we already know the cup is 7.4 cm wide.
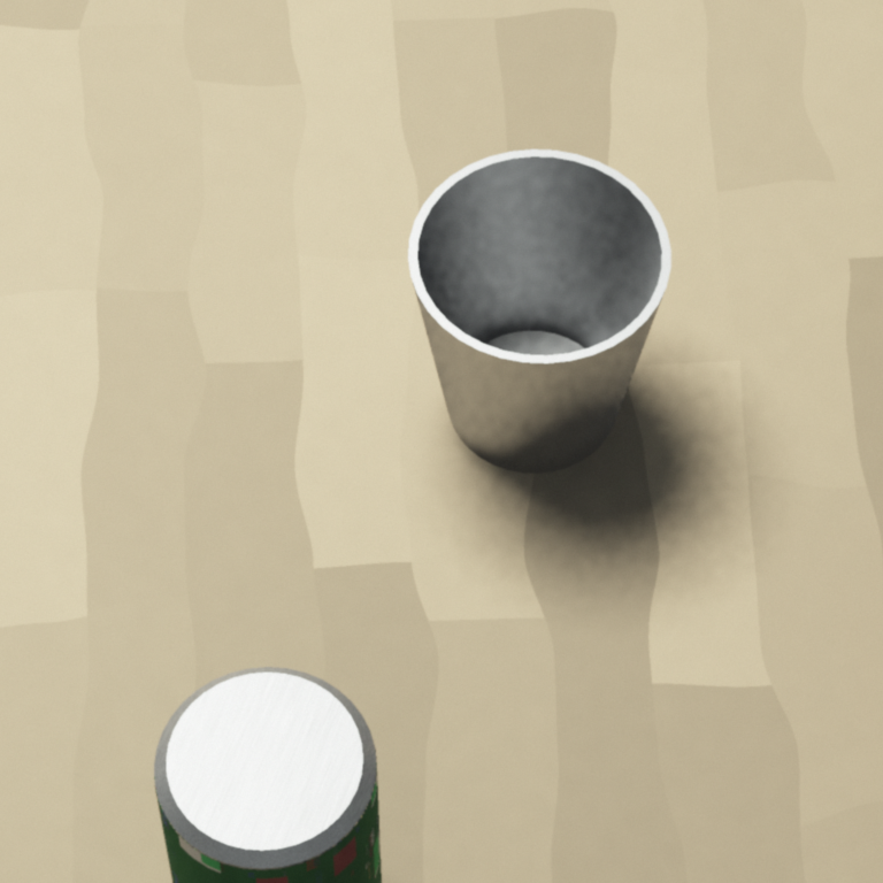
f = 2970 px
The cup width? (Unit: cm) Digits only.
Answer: 7.4
